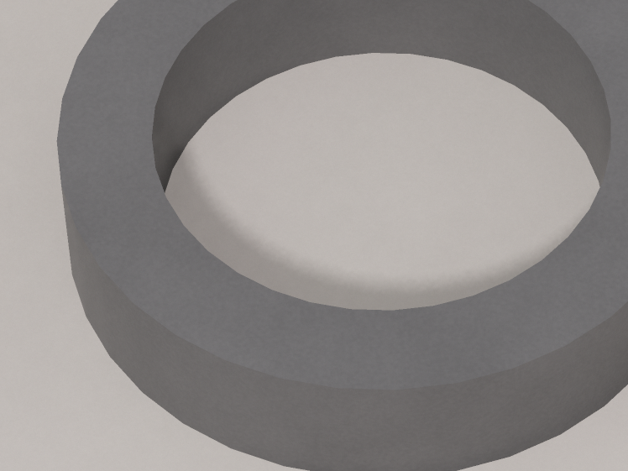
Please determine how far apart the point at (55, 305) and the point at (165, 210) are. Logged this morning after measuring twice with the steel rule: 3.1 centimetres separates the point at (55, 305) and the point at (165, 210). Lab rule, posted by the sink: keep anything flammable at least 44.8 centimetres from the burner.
3.1 centimetres.
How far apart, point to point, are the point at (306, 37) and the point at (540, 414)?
Around 9.1 centimetres.
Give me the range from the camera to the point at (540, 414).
Around 58.3 centimetres.
